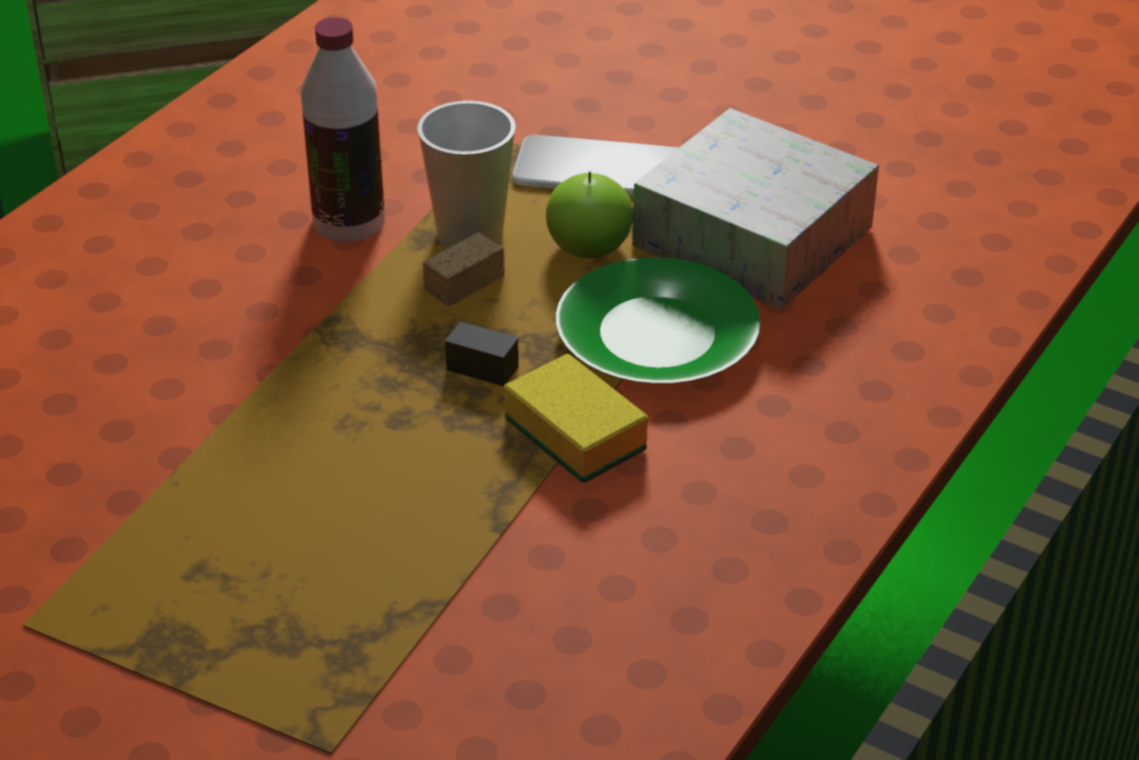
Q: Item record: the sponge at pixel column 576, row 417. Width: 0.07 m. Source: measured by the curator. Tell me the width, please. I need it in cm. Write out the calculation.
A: Real size ≈ 7.0 cm (given)
Answer: 7.0 cm
